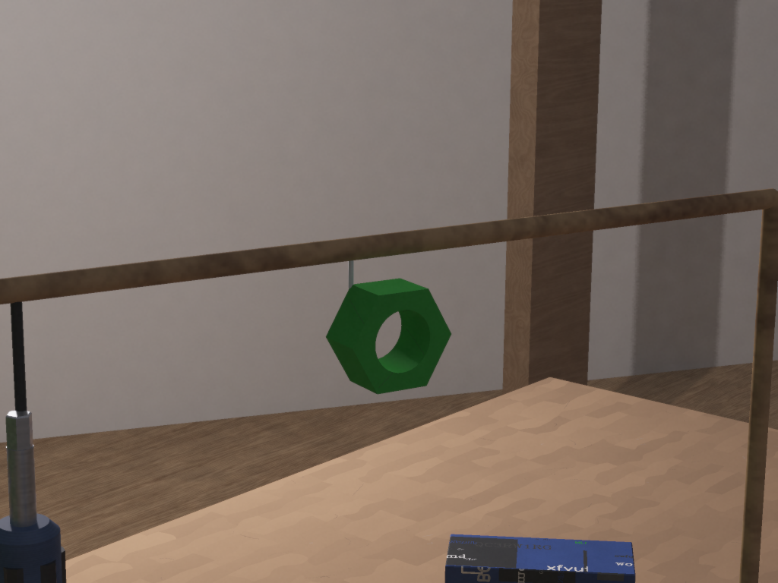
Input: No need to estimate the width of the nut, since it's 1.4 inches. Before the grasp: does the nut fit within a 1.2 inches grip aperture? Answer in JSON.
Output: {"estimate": false}
